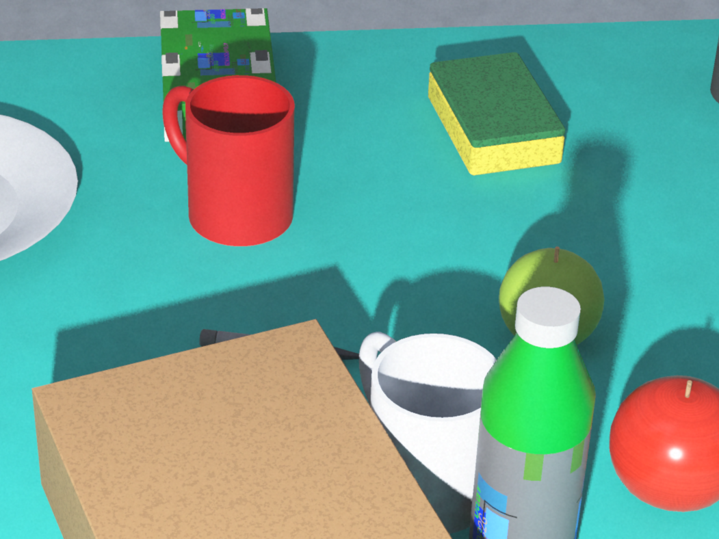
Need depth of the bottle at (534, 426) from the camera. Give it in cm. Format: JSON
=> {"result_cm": 94.9}
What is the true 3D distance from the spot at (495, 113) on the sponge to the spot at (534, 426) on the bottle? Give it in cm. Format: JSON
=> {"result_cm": 42}
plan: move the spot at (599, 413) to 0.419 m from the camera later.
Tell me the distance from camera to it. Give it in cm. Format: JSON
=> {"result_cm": 113.9}
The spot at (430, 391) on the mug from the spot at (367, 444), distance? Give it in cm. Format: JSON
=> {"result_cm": 8.6}
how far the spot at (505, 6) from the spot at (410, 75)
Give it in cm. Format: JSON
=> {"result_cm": 165}
